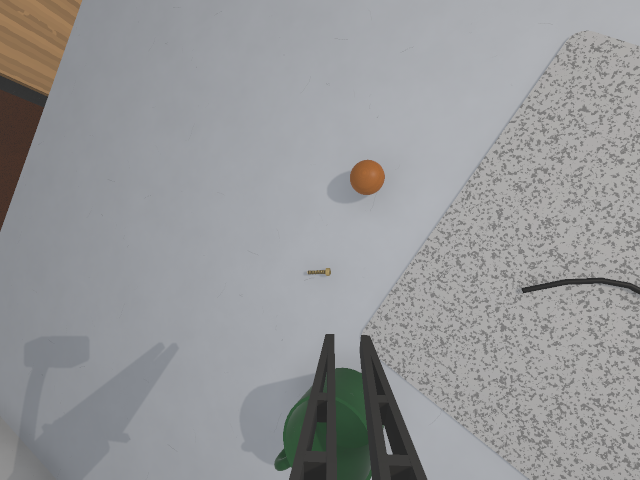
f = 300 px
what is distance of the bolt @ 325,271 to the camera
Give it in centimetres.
Maybe 36.1 centimetres.
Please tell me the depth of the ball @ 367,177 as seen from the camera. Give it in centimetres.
I'd estimate 32.3 centimetres.
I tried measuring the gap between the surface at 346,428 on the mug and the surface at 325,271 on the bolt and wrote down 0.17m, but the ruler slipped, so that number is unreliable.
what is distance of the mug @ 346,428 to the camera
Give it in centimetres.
It's 34.5 centimetres away.
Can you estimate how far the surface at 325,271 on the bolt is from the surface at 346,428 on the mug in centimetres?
Around 18.2 centimetres.
